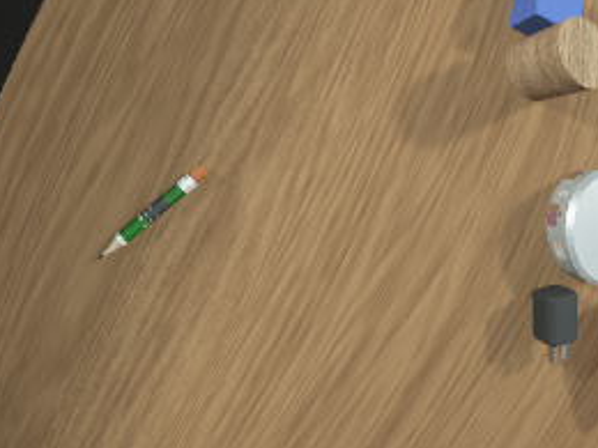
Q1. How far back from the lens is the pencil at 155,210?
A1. 336 millimeters

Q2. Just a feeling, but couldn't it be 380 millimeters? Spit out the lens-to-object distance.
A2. 336 millimeters

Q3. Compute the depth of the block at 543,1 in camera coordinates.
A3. 327 millimeters

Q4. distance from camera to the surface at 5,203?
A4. 331 millimeters

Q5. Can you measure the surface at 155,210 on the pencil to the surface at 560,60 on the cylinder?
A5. 289 millimeters

